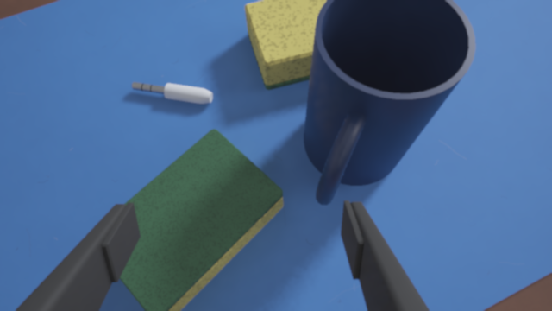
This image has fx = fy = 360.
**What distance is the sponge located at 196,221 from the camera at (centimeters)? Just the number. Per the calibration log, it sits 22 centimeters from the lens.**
22

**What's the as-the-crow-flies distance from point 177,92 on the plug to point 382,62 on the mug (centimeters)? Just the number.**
16

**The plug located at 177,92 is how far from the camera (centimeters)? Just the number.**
28

